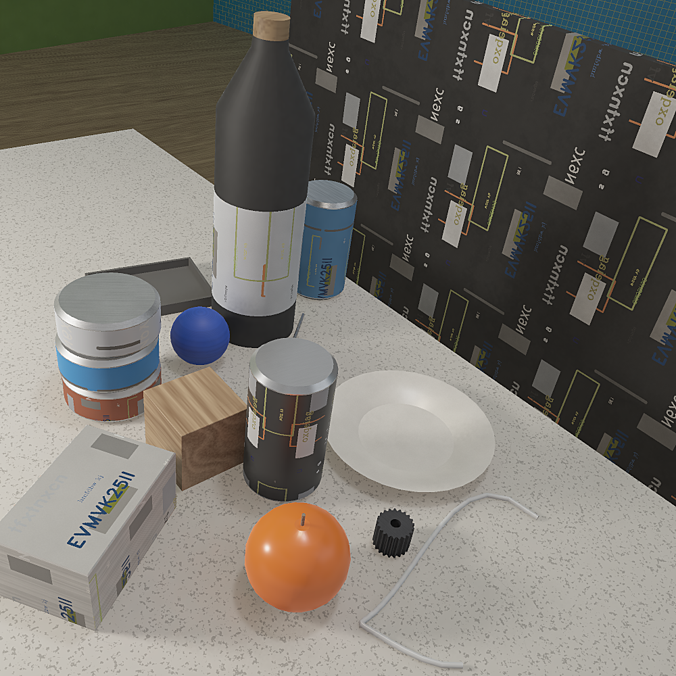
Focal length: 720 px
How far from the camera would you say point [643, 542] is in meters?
The depth is 0.591 m.

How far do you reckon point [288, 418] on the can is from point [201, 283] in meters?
I'd say 0.34 m.

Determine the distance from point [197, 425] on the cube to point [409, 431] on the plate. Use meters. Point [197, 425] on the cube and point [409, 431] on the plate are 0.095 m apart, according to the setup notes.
Straight line: 0.095 m.

